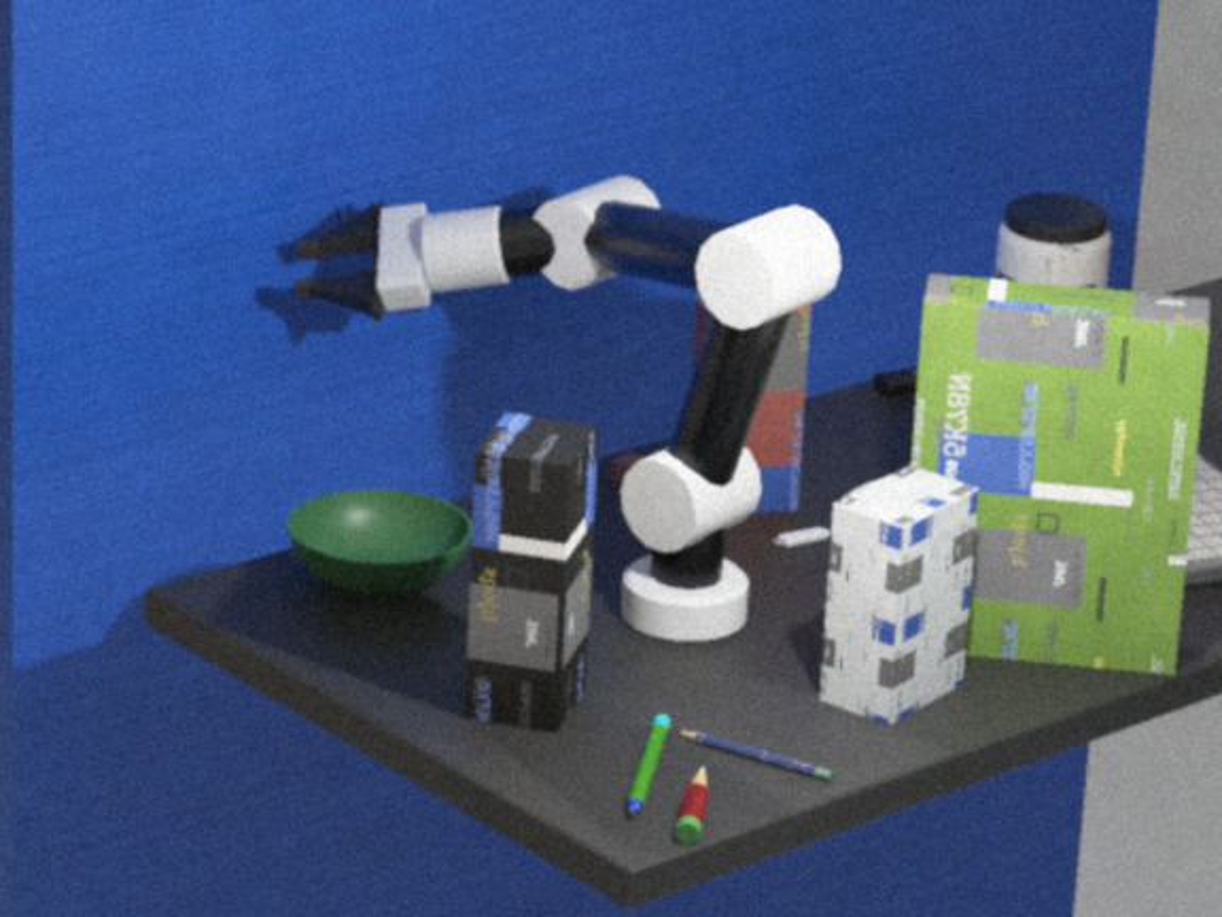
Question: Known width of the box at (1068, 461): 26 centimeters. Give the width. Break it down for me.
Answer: Real size = 26.0 cm (as stated)
There's nothing to calculate: the width is 26.0 cm.
